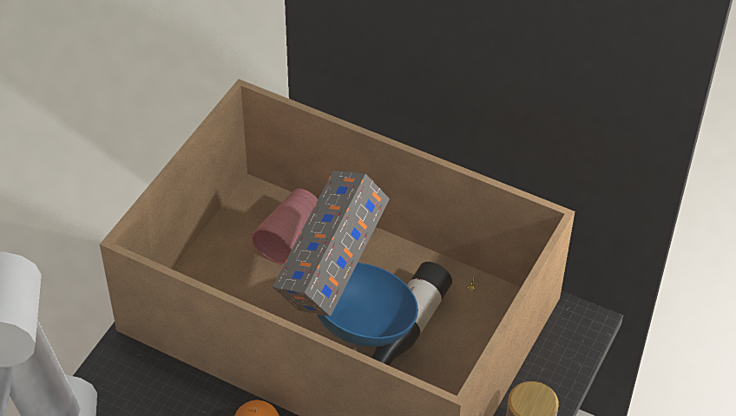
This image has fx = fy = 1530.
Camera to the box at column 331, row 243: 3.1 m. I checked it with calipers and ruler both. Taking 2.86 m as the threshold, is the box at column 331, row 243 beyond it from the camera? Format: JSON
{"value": true}
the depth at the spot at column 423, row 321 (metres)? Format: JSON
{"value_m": 3.3}
